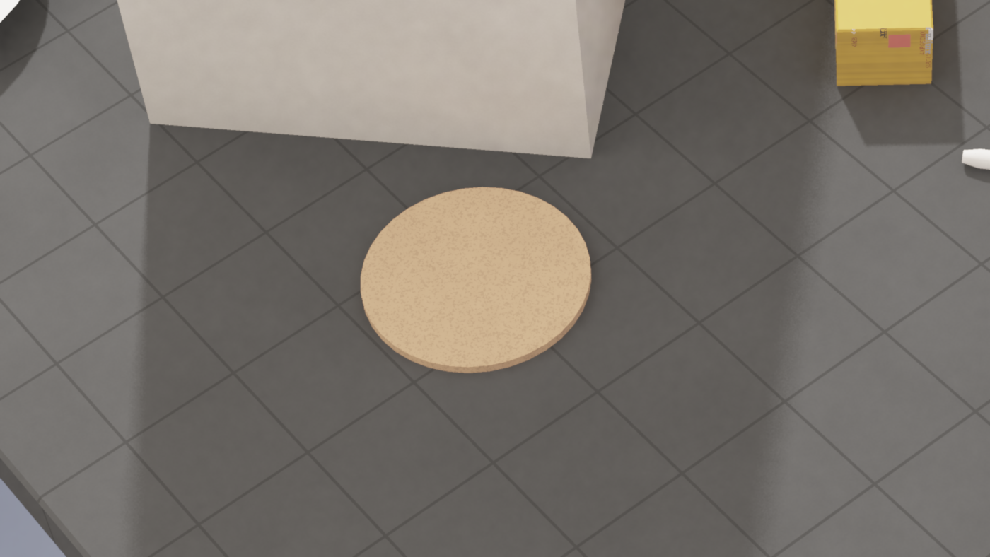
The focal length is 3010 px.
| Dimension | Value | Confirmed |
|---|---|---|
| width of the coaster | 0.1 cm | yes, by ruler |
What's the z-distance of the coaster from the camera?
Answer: The camera is 1.27 m from the coaster.
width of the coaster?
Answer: That 0.1 cm doesn't fit this picture. I'd estimate 0.1 m.
